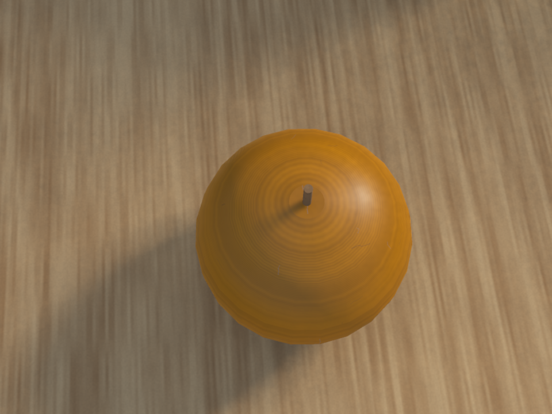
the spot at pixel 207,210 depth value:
205 mm.
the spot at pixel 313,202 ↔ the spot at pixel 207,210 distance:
34 mm.
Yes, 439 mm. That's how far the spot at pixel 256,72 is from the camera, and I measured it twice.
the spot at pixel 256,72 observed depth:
439 mm.
